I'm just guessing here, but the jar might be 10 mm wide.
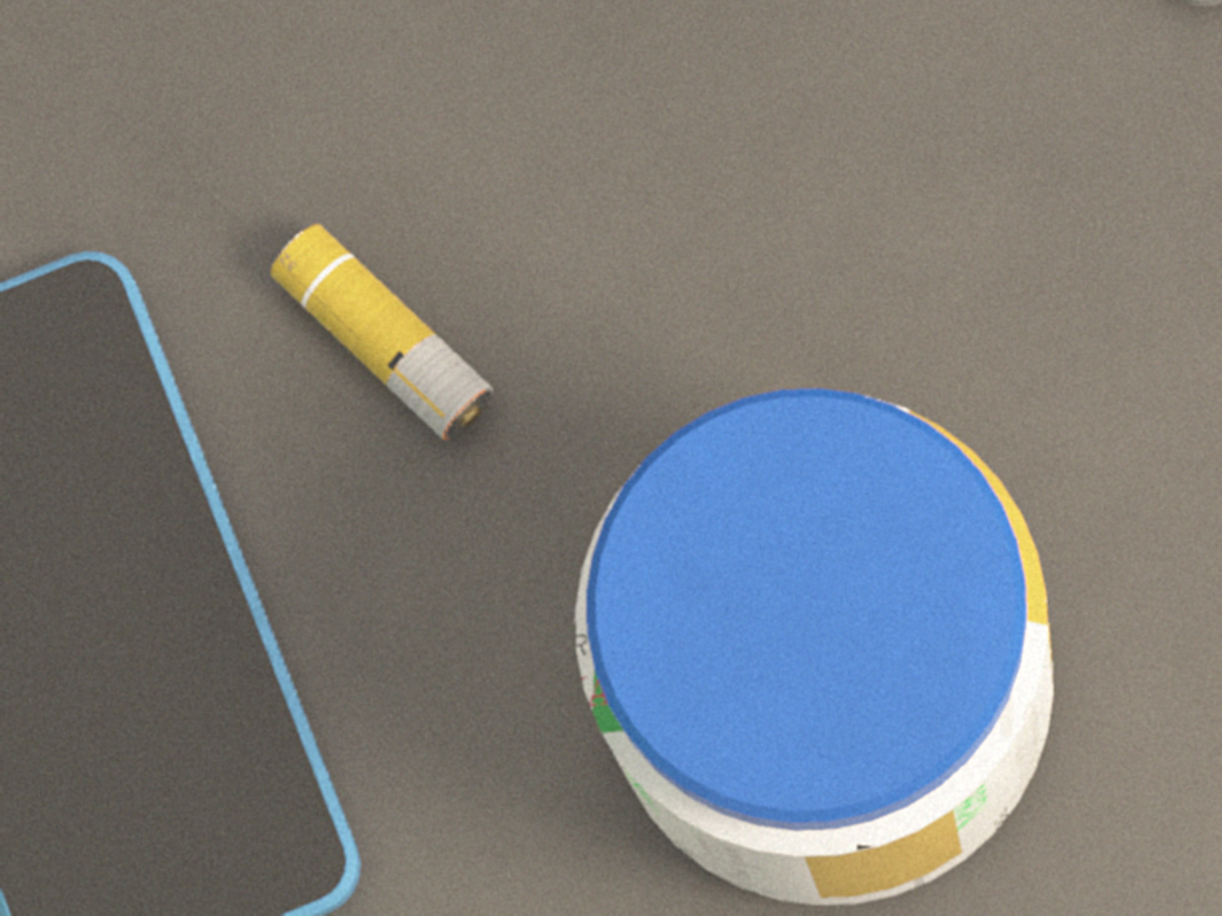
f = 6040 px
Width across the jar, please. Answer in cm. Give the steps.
Depth ≈ 113.2 cm
Edges: (603, 732), (1038, 558)
Size in the image = √((1038 − 603)² + (732 − 558)²) = 469 px
Actual size = depth × size in the image ÷ focal length = 113.2 × 469 ÷ 6040 = 8.8 cm
